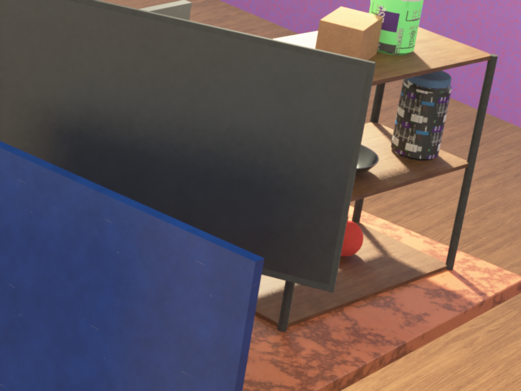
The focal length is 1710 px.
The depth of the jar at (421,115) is 2.99 m.
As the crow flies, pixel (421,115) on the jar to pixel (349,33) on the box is 0.29 m.
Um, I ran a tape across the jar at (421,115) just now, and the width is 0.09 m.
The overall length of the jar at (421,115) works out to 0.16 m.
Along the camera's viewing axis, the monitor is 2.81 m out.
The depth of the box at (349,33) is 2.95 m.
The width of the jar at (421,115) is 0.09 m.
